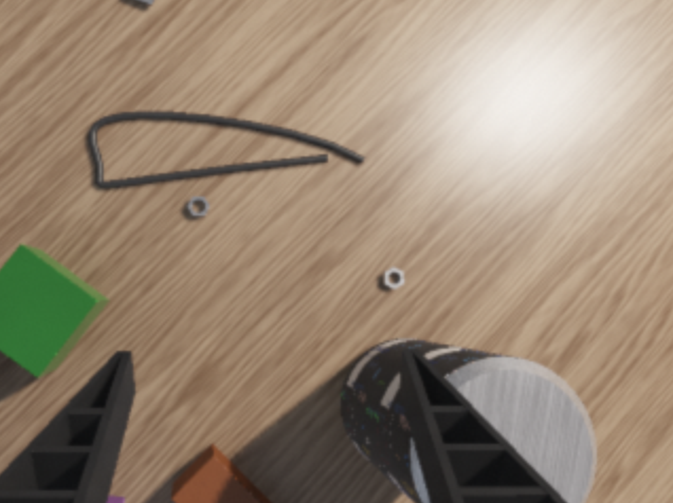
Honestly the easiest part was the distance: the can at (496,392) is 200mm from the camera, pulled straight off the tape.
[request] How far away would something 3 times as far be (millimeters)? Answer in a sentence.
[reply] Going by the figure you gave, it's 600mm.
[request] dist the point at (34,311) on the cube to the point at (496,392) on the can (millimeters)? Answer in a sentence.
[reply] It comes to 159mm.
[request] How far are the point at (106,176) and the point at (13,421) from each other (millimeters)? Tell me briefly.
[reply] 107mm
